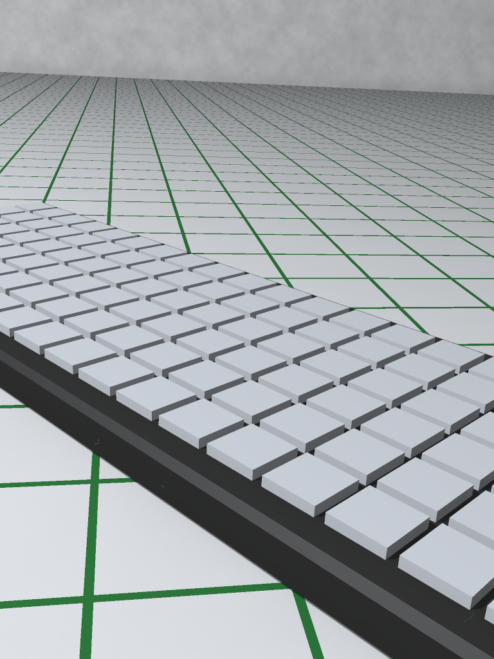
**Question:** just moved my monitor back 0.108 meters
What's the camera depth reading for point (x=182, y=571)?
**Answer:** 0.165 meters

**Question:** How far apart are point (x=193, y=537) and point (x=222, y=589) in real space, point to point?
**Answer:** 0.019 meters

